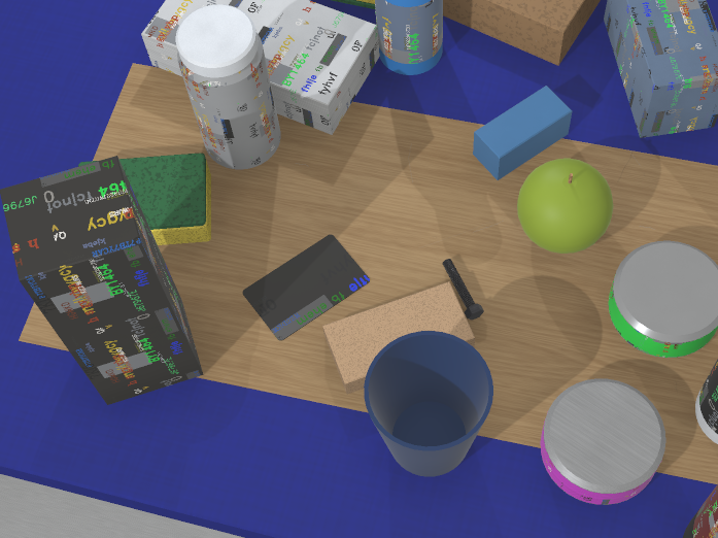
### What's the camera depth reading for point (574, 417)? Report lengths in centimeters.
77.9 centimeters

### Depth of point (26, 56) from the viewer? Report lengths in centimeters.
100.5 centimeters

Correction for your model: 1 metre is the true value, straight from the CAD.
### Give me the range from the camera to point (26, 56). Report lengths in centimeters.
100 centimeters

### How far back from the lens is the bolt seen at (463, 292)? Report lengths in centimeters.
85.5 centimeters

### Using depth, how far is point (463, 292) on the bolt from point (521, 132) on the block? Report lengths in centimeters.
14 centimeters

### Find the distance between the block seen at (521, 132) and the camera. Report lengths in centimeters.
89.3 centimeters

